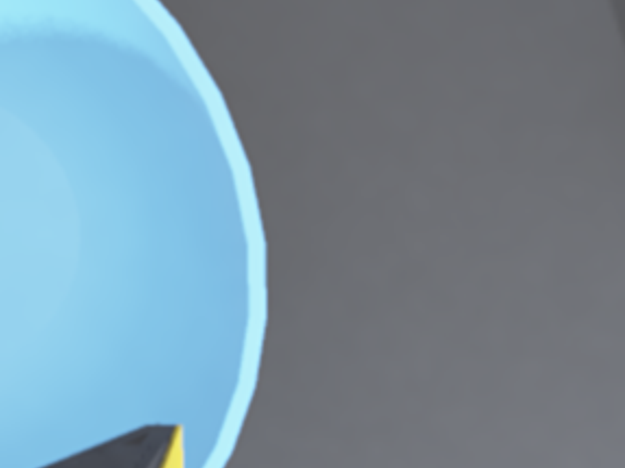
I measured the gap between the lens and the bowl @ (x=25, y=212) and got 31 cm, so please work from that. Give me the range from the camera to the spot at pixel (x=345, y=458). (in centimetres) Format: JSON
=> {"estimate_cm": 32.9}
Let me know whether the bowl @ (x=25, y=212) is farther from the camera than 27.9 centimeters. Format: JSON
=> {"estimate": true}
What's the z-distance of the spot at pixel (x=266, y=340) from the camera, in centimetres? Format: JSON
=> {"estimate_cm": 32.2}
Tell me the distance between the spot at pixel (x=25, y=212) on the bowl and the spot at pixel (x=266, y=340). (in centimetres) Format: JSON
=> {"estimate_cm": 8.5}
